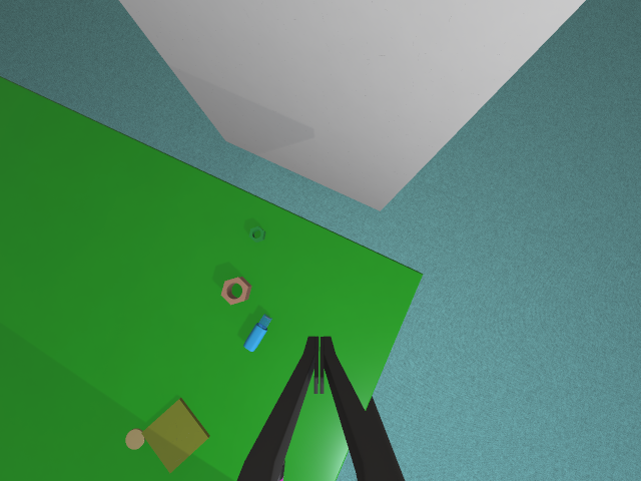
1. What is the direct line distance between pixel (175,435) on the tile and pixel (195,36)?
84.9 cm
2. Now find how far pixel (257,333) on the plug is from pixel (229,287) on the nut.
7.1 cm
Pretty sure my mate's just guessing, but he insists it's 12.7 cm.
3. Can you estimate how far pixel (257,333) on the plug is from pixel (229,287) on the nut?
7.1 cm
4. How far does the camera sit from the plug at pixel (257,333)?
30.9 cm
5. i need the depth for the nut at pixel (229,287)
32.1 cm
